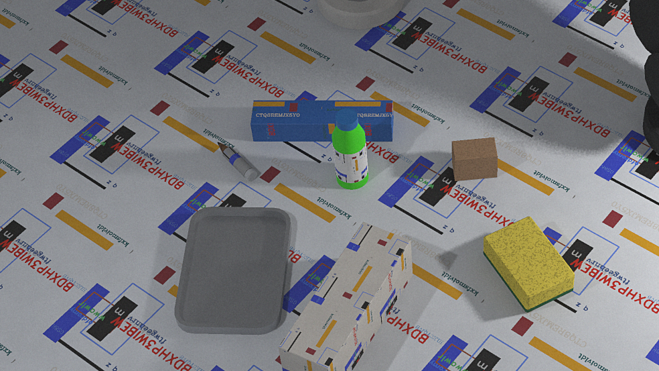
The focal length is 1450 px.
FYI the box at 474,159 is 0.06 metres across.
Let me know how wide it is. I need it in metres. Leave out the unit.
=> 0.06
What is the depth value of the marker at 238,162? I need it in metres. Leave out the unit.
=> 1.95
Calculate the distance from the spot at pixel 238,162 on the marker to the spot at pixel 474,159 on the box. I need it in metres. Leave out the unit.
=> 0.32
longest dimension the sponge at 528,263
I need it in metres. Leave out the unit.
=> 0.11
